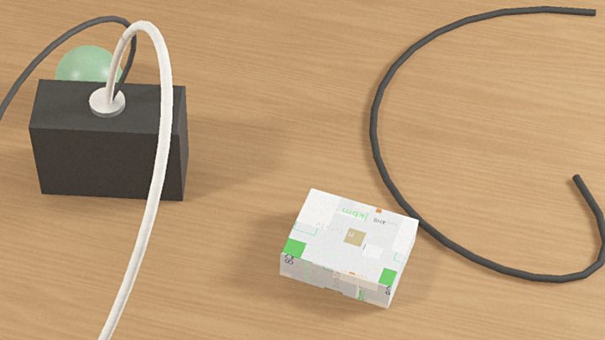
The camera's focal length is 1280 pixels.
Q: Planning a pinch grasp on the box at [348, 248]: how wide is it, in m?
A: Around 0.089 m, I'd say.
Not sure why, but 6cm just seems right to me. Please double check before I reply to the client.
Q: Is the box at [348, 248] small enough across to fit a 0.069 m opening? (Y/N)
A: N
